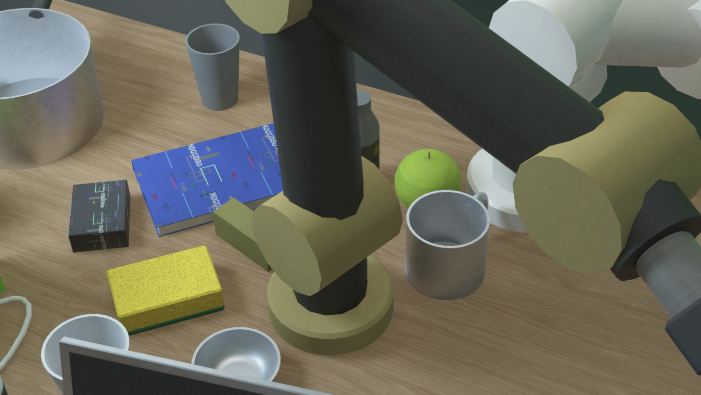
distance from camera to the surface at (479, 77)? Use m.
Approximately 0.842 metres.
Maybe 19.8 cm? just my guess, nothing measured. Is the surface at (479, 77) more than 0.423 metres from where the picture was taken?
Yes.
